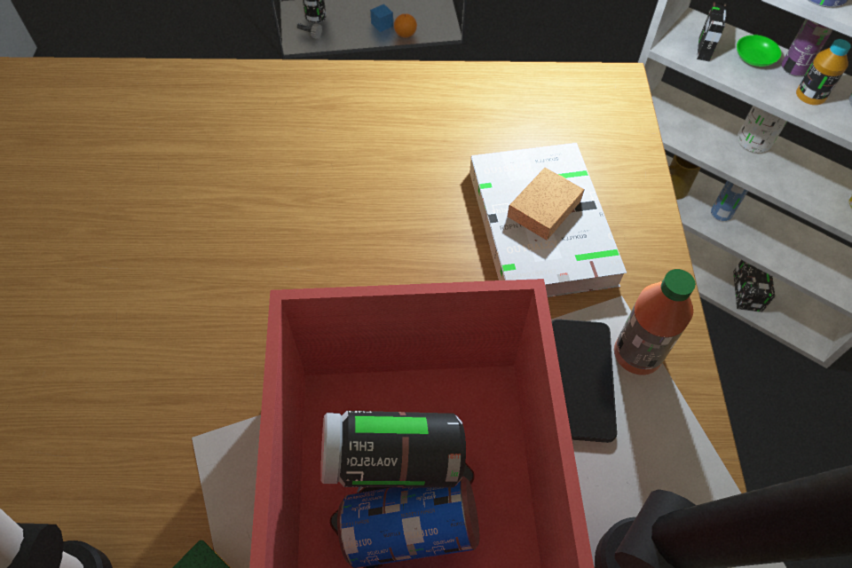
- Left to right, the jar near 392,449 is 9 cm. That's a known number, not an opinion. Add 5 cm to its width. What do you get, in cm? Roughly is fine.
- 14 cm
